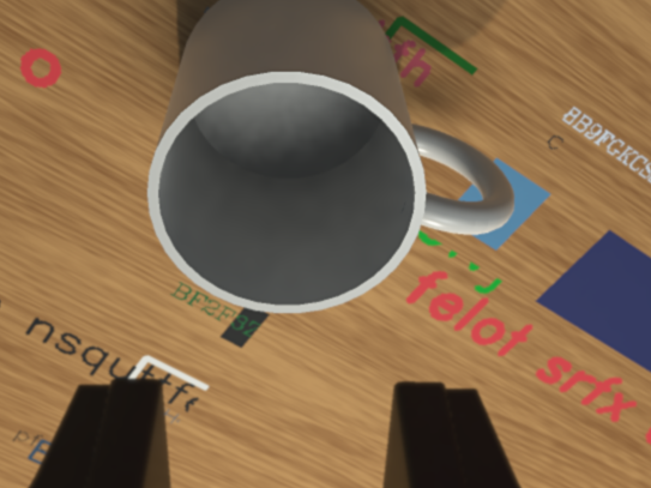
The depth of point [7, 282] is 0.36 metres.
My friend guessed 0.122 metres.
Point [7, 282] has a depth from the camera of 0.36 metres.
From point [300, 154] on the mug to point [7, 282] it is 0.135 metres.
